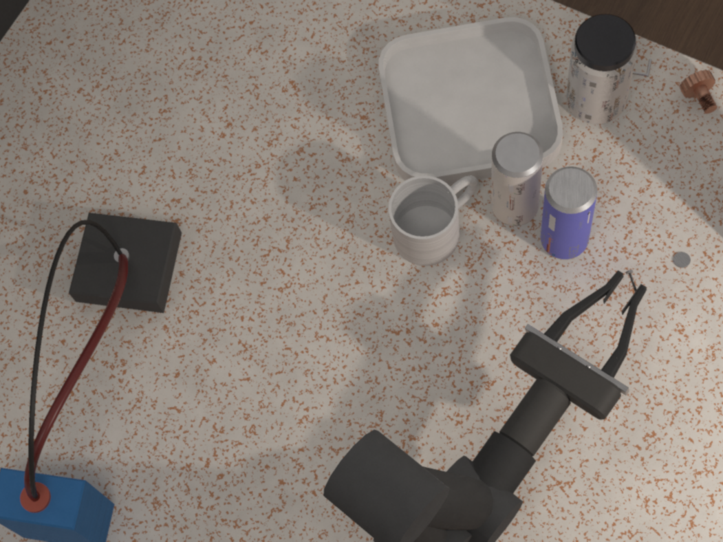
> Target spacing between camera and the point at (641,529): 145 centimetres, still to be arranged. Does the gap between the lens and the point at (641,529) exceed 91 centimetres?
yes
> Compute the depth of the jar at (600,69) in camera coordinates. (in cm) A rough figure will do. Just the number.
146
